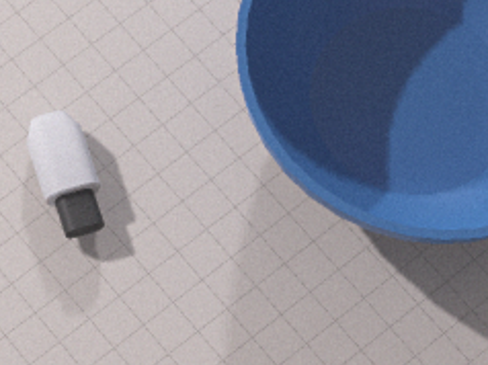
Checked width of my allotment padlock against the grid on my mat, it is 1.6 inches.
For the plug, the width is 0.7 inches.
